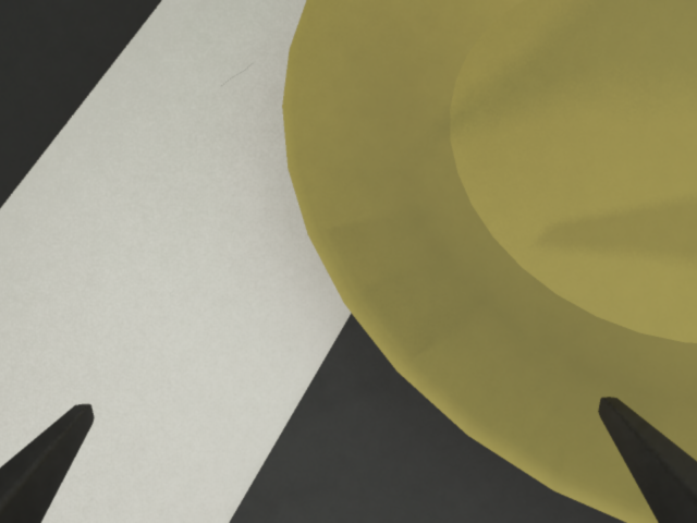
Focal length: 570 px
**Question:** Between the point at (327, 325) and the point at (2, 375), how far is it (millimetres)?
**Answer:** From the point at (2, 375) to the point at (327, 325) it is 89 mm.

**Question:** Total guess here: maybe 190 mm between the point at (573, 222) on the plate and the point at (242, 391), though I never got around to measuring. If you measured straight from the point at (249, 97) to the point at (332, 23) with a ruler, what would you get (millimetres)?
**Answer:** The distance from the point at (249, 97) to the point at (332, 23) is 37 mm.

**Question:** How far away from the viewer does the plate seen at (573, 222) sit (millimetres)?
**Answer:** The depth at the plate seen at (573, 222) is 163 mm.

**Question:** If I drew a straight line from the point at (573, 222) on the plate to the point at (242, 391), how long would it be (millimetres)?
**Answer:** Between the point at (573, 222) on the plate and the point at (242, 391), the distance is 104 mm.

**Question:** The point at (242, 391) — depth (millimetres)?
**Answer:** The range from the camera to the point at (242, 391) is 151 mm.

